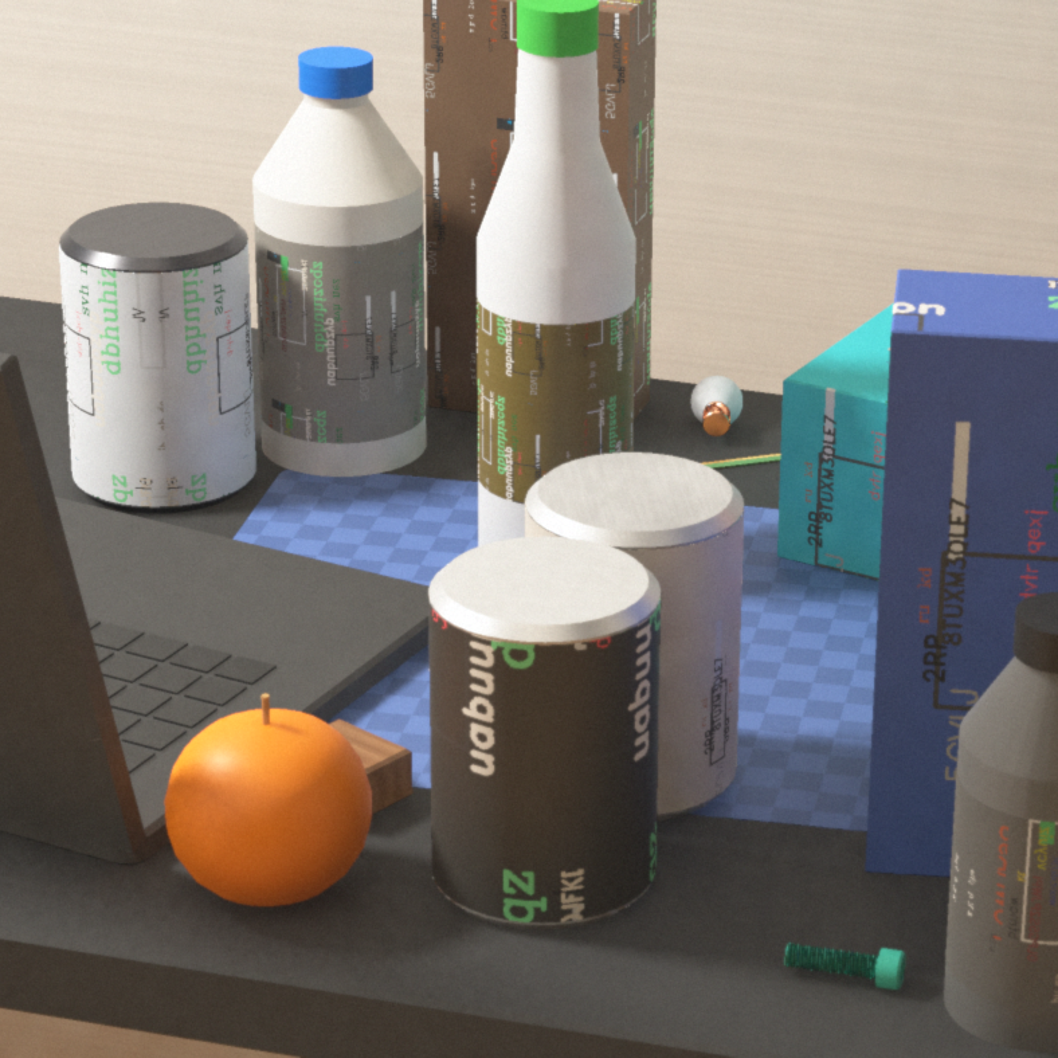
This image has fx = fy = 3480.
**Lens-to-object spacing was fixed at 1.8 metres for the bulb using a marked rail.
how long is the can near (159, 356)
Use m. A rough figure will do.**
0.15

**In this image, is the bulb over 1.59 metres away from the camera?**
yep

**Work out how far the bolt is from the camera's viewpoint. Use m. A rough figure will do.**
1.33

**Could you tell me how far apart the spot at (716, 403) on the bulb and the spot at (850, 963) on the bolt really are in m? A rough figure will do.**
0.53

